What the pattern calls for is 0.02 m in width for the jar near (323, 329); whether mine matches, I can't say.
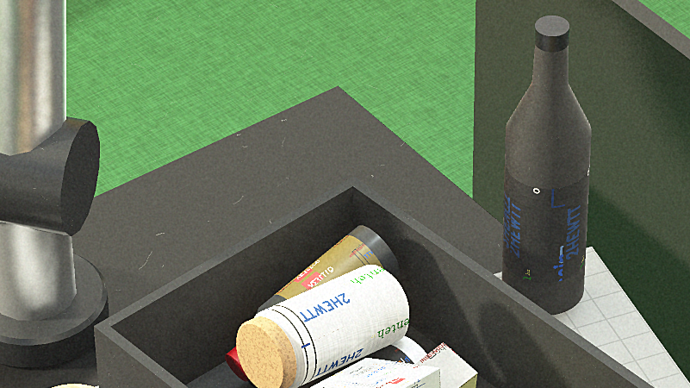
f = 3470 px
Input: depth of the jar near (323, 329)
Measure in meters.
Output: 2.93
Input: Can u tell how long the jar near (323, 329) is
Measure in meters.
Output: 0.15
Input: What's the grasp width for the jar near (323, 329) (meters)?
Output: 0.07
